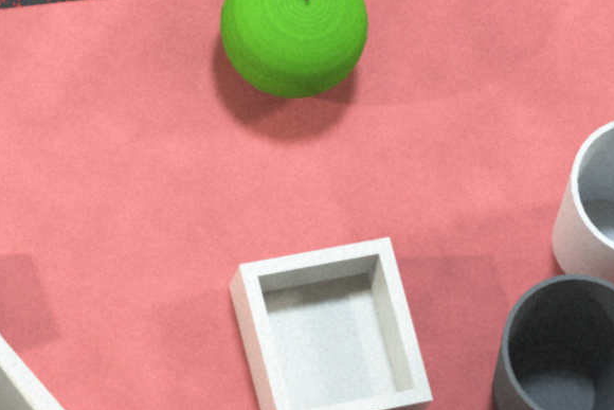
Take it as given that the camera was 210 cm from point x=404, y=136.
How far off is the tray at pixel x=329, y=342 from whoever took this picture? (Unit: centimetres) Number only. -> 205
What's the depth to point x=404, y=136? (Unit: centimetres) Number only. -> 210
